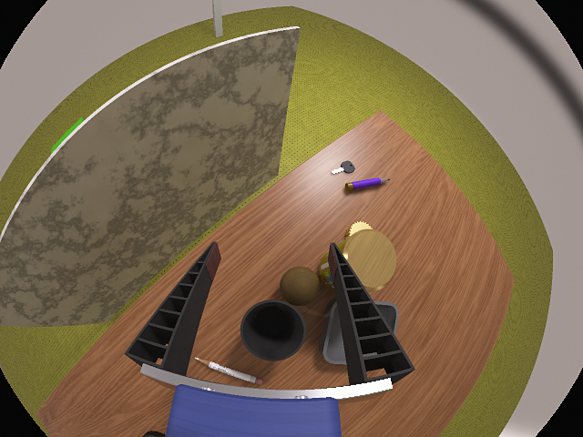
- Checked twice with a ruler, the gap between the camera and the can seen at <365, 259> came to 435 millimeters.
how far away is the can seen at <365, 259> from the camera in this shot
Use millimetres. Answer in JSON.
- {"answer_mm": 435}
